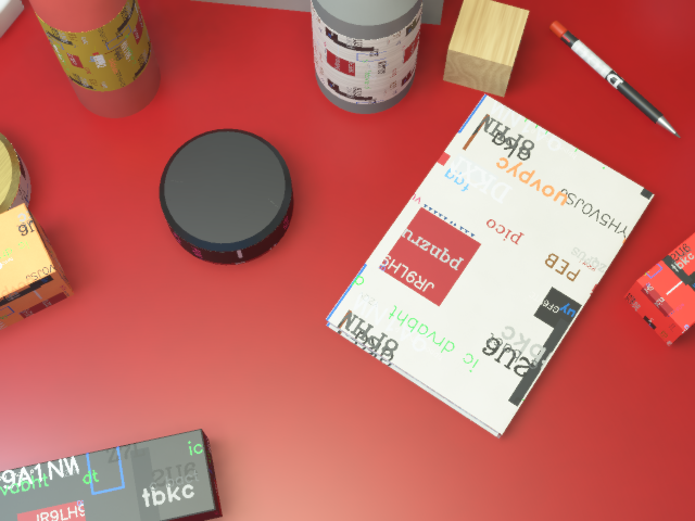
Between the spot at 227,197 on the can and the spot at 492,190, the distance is 0.173 m.
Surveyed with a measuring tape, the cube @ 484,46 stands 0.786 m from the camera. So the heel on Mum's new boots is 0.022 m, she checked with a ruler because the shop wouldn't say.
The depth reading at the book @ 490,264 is 0.767 m.
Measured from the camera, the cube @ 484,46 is 0.786 m away.
